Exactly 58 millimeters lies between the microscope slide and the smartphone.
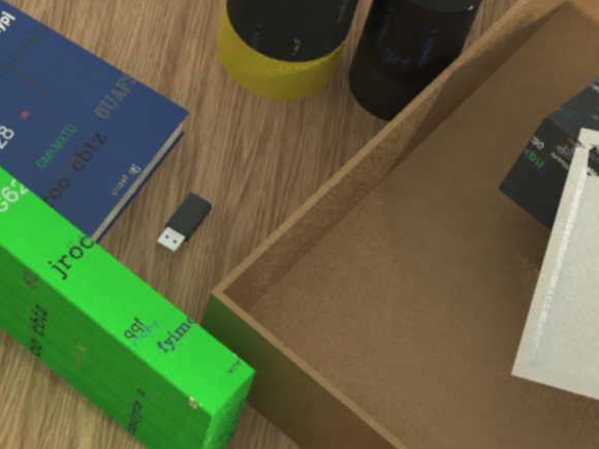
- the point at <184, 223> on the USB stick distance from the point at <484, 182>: 188 millimeters
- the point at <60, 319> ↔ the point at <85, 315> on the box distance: 28 millimeters
